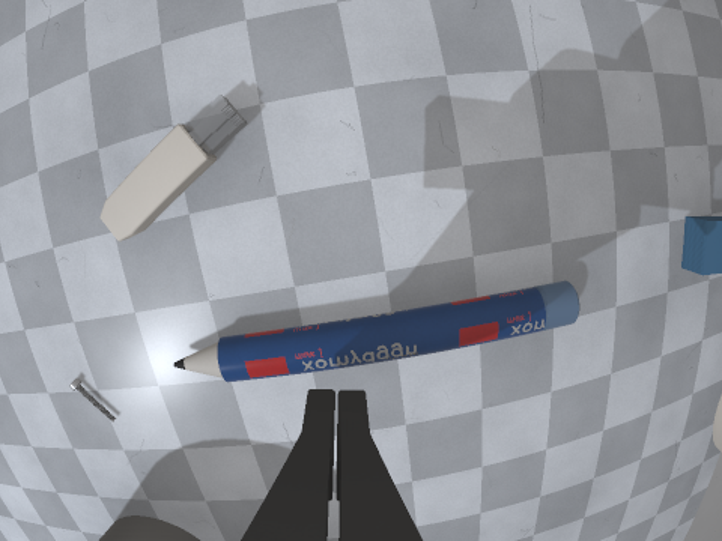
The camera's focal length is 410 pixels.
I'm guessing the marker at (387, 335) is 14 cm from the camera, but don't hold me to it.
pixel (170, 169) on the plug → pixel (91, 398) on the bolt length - 10.2 cm
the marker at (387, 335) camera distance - 12.6 cm
